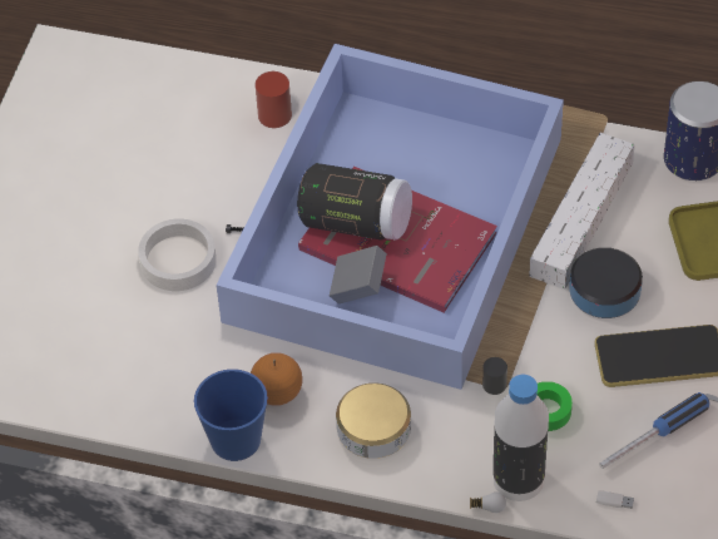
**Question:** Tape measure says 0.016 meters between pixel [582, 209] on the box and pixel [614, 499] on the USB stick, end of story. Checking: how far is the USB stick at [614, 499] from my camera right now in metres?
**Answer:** Approximately 2.54 meters

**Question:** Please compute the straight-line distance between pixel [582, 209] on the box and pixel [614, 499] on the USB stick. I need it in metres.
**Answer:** 0.016 meters can't be right. It looks like about 0.39 meters.

